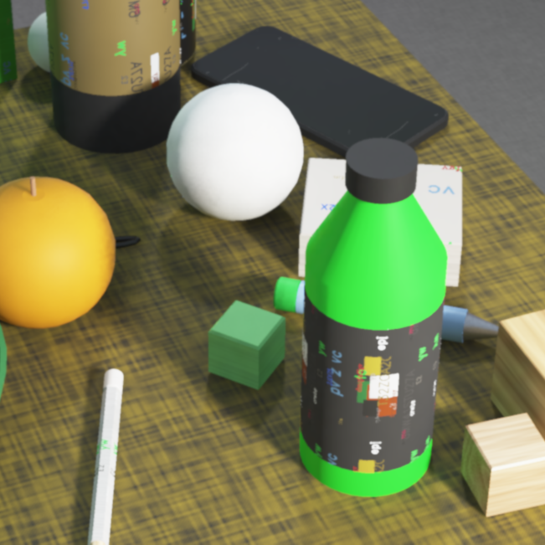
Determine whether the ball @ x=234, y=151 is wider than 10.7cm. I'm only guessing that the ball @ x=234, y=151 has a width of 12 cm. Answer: no
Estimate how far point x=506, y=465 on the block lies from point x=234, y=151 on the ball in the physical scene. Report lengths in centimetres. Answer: about 23.6cm
